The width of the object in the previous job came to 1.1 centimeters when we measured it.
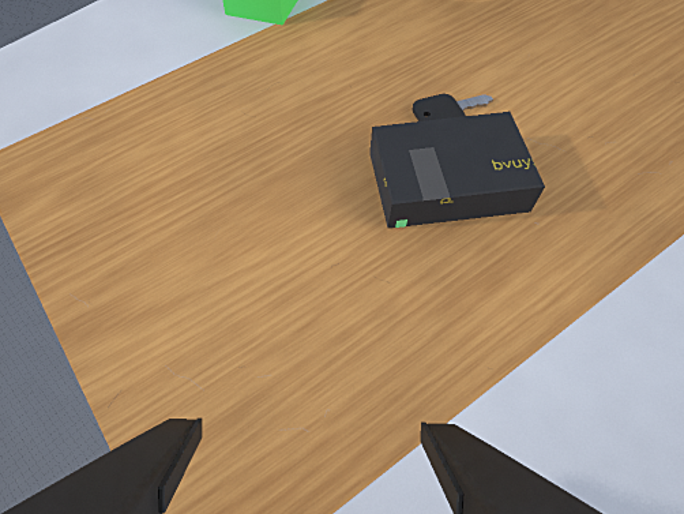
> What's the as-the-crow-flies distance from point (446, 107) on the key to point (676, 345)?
About 16.1 centimeters.
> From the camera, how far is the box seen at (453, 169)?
About 23.4 centimeters.
